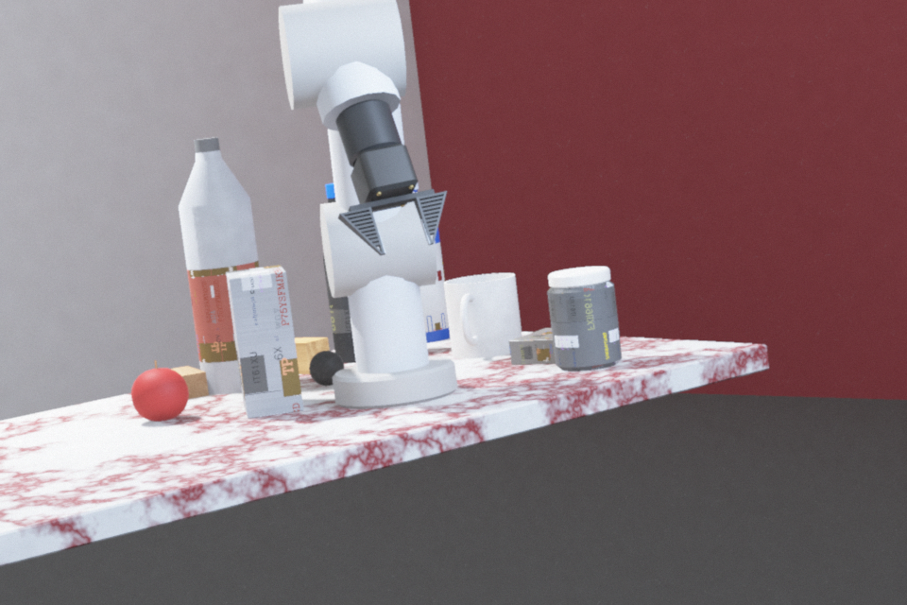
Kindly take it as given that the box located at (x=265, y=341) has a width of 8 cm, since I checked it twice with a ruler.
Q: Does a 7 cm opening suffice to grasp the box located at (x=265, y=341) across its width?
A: No.
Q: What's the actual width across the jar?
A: 9 cm wide.
